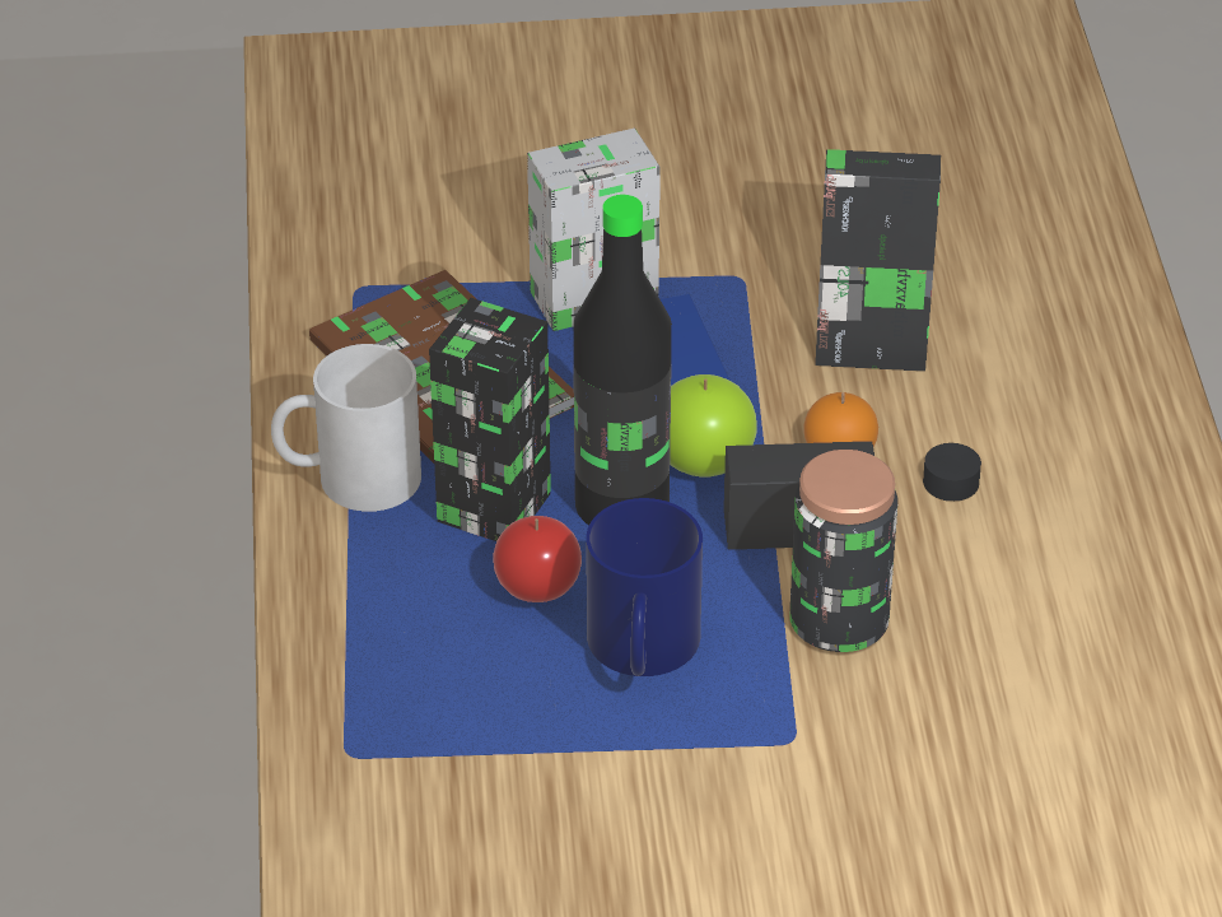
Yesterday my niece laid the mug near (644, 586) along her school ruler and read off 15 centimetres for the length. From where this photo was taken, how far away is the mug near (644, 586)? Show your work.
True span = 15.0 cm (from the question)
Opposite edges: (644, 498), (644, 675)
Span in pixels = 675 - 498 = 177 px
Focal length: about 3450 px
Distance = focal length * true span / span in pixels = 3450 * 15.0 / 177 = 292.4 cm
